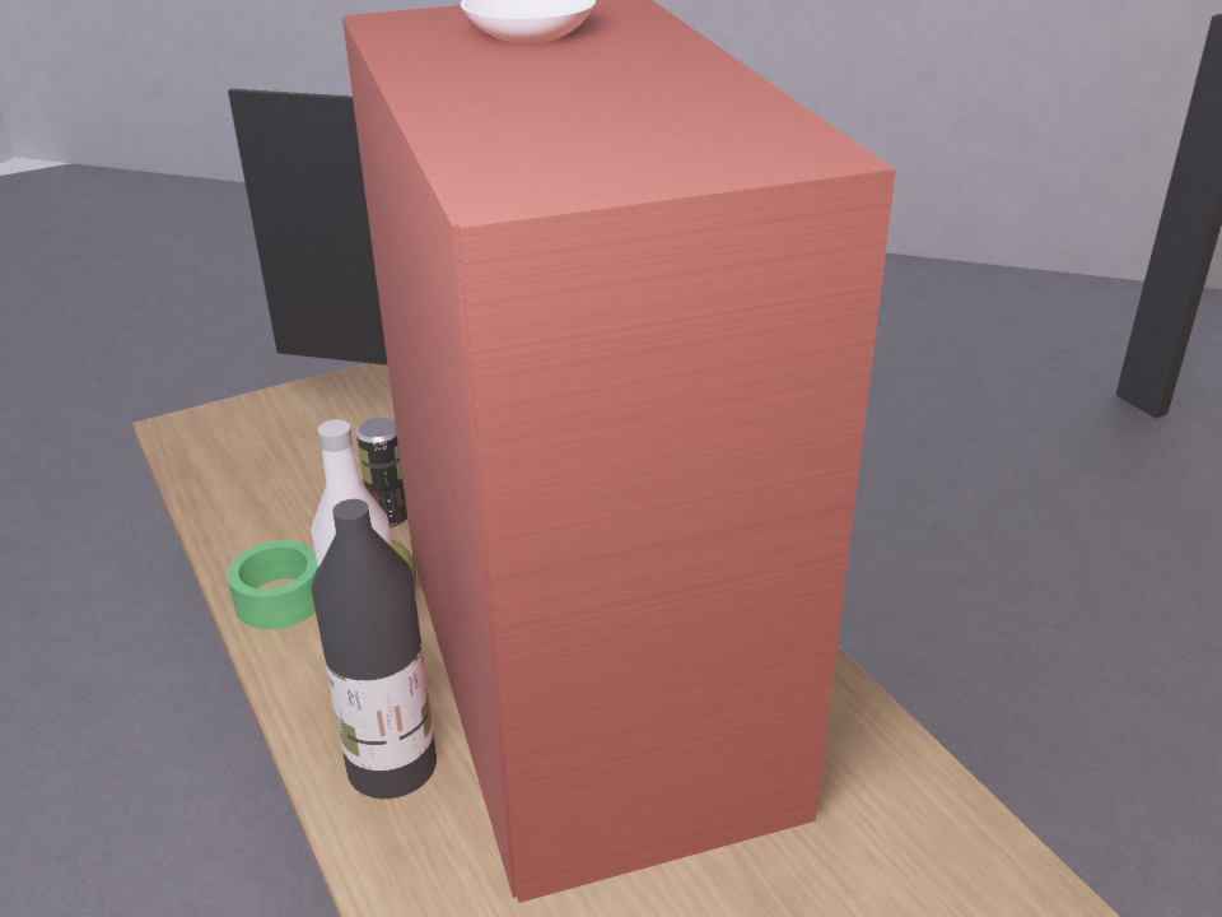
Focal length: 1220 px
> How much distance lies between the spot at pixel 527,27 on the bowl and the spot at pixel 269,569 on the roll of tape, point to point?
A straight line from the spot at pixel 527,27 on the bowl to the spot at pixel 269,569 on the roll of tape would be 72.3 centimeters long.
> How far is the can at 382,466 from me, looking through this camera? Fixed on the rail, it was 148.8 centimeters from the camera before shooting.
Along the camera's viewing axis, the can at 382,466 is 148.8 centimeters out.
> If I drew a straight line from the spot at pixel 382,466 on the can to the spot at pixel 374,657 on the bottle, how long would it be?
The segment joining the spot at pixel 382,466 on the can and the spot at pixel 374,657 on the bottle has a length of 44.5 centimeters.
